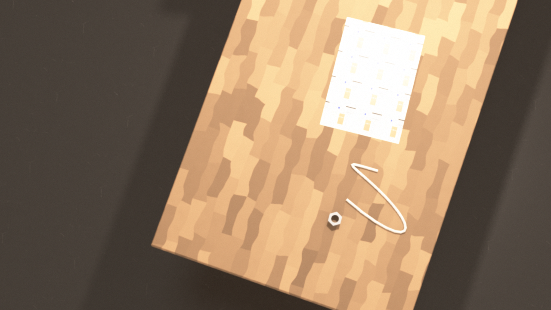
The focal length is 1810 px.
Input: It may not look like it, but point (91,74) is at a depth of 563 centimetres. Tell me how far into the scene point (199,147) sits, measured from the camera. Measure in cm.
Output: roughly 489 cm
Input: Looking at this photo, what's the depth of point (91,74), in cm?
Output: 563 cm
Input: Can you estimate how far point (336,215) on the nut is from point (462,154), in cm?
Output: roughly 38 cm
